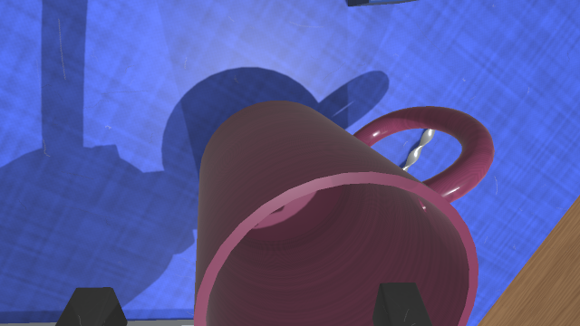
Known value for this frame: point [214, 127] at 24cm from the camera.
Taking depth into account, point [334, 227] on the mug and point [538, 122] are 18cm apart.
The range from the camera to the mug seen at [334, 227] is 25cm.
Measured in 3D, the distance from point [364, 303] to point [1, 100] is 22cm.
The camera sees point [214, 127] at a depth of 24cm.
